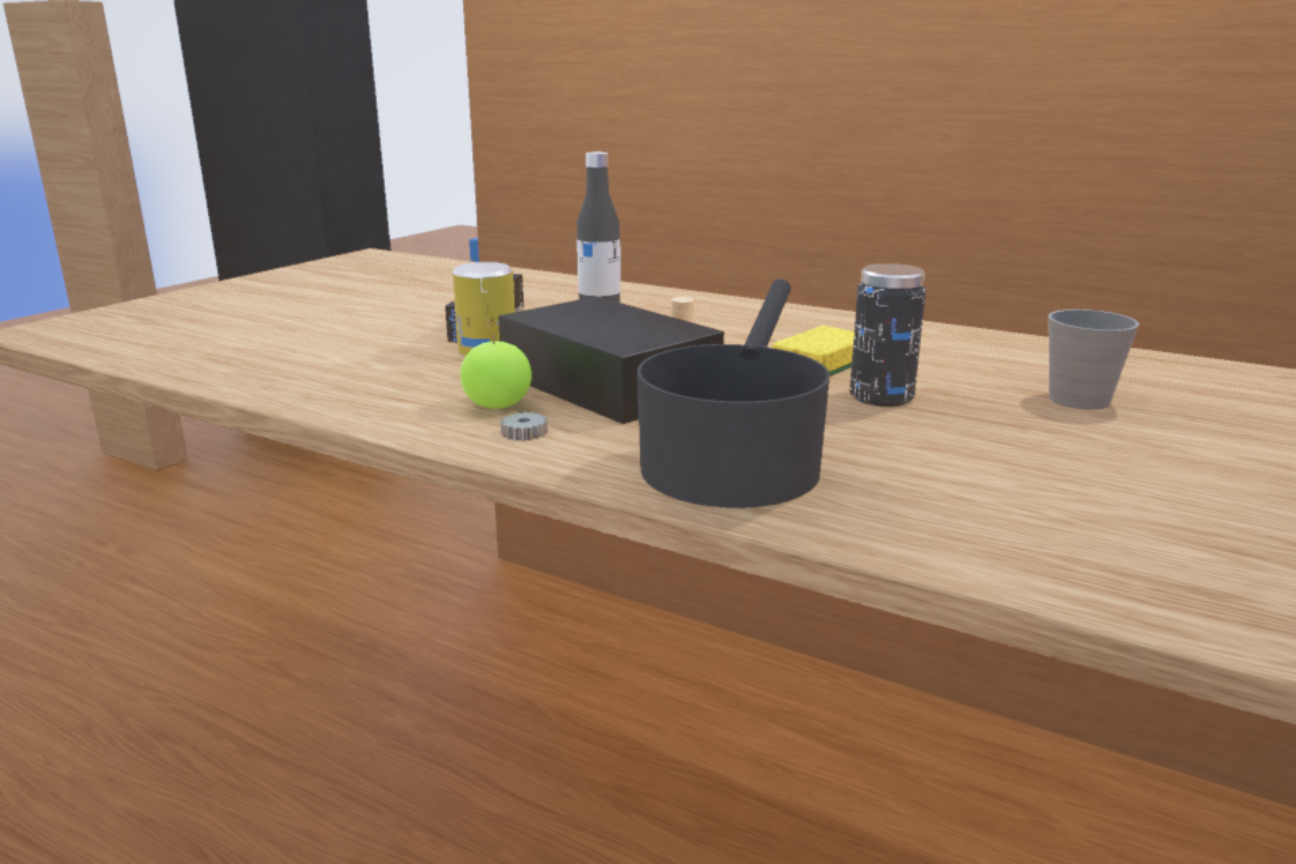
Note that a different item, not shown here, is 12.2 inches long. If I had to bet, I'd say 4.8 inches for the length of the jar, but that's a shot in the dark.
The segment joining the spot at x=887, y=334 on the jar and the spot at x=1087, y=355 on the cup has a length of 8.3 inches.
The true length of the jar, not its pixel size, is 5.9 inches.
